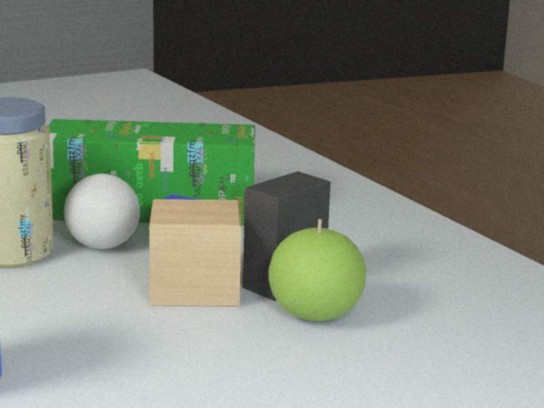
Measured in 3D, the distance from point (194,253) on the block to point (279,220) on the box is 2.7 inches.
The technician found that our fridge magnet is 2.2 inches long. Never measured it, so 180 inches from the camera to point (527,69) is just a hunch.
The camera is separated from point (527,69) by 175.9 inches.
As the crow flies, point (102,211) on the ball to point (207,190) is 4.8 inches.
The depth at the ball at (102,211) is 38.6 inches.
